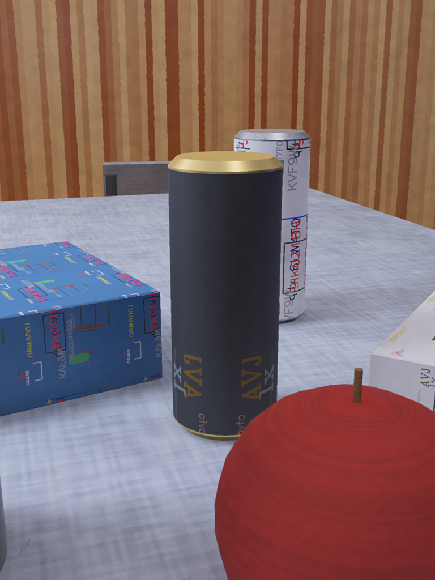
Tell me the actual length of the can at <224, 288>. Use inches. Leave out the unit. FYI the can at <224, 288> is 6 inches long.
6
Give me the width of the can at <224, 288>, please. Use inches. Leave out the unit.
2
